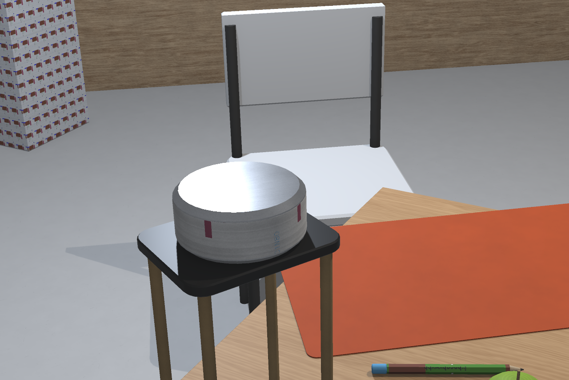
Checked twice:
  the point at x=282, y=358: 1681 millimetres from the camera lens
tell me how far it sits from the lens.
1681 millimetres

